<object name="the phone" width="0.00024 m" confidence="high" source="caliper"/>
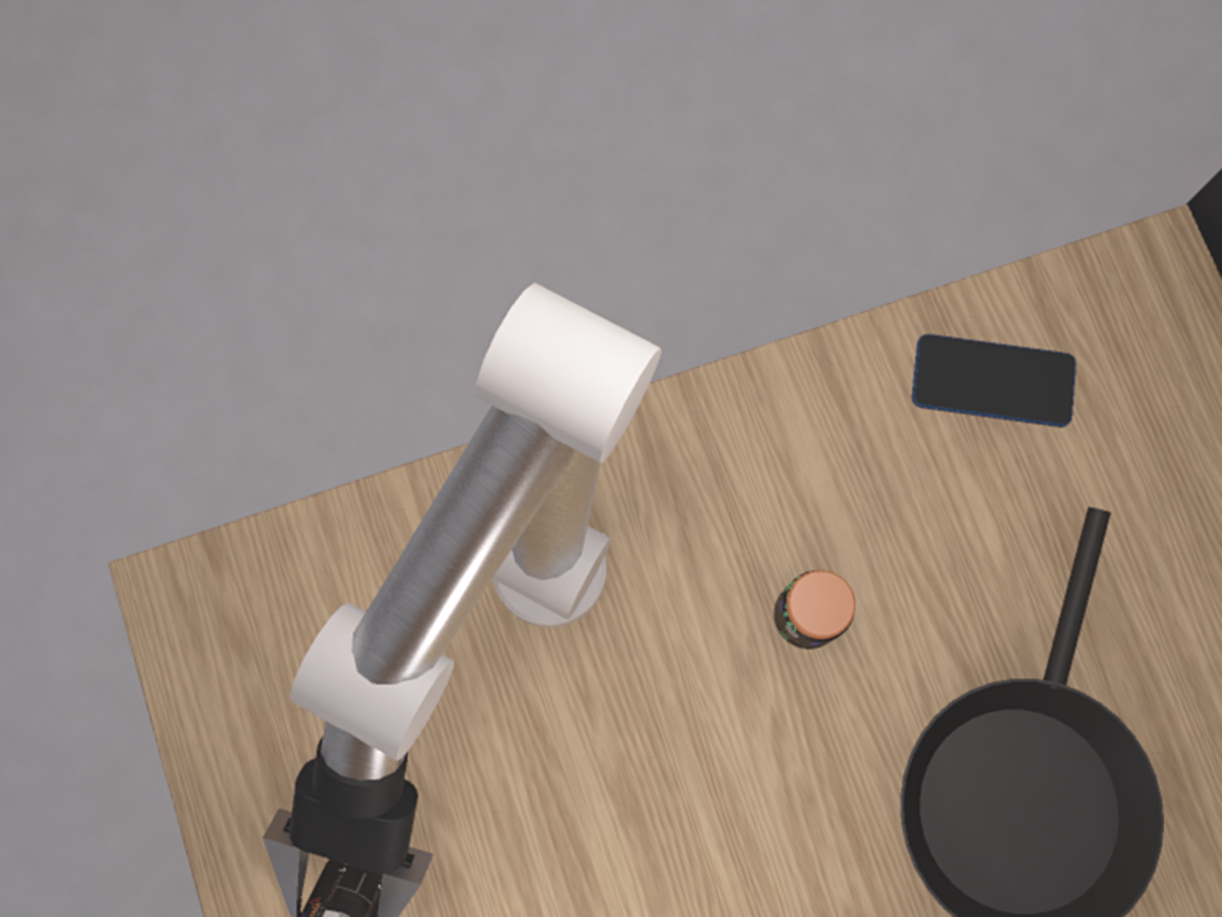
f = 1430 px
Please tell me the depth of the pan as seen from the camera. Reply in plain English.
1.34 m.
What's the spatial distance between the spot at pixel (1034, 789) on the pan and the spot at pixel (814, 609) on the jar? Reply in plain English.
0.28 m
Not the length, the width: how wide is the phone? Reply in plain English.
It looks closer to 0.07 m, so I'd double-check that 0.00024 m.
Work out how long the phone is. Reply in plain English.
Estimated 0.16 m.
